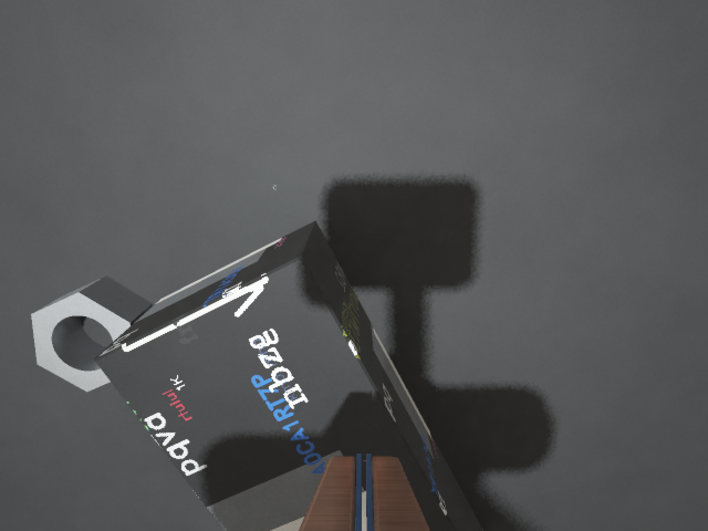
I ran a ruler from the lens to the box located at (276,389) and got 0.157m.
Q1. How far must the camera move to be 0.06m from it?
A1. 0.097m

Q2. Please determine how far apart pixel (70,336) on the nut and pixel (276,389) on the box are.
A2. 0.113m

